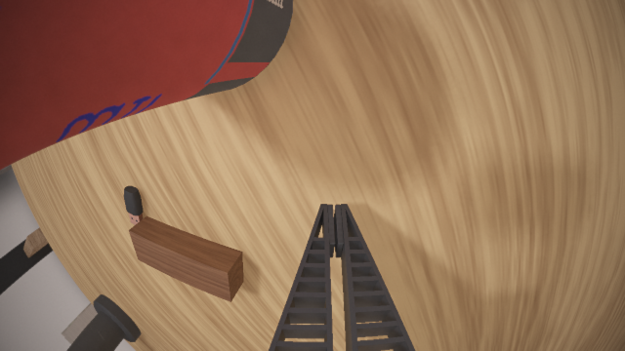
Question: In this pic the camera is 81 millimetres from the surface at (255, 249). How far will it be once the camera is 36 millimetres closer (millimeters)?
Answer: 45 millimetres

